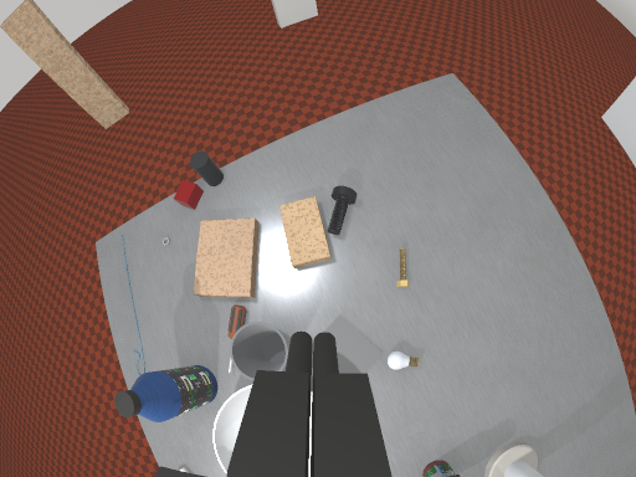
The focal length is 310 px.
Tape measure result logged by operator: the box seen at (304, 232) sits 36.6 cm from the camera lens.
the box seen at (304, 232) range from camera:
36.6 cm.
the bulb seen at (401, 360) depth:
30.7 cm.
